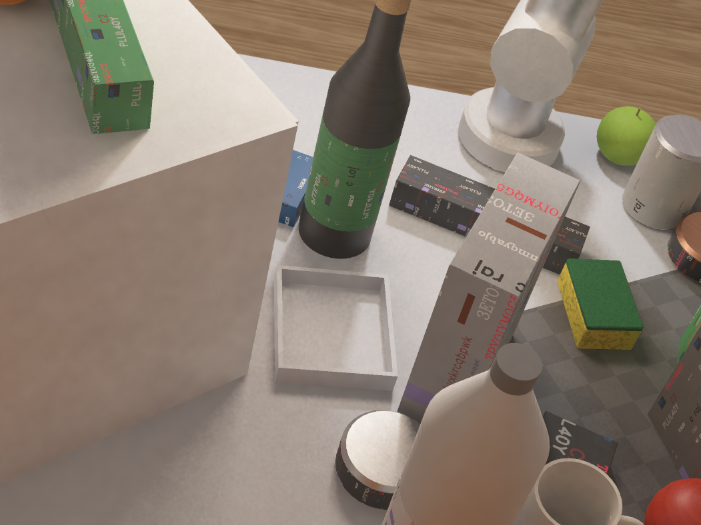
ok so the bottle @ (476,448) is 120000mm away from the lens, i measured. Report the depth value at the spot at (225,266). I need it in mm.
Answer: About 991mm
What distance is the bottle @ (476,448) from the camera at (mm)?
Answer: It looks closer to 809mm, so I'd double-check that 120000mm.
